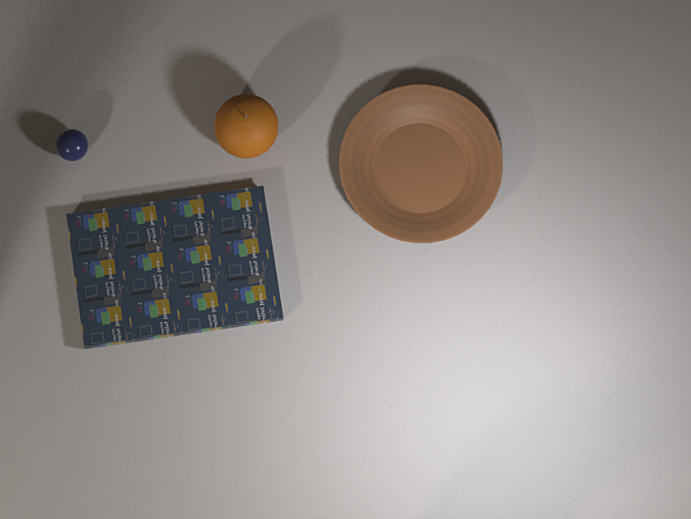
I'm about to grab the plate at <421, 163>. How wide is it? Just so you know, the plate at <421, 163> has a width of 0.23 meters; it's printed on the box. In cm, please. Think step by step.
True size ~ 23.0 cm (given)
No estimate is needed, so the answer is 23.0 cm.
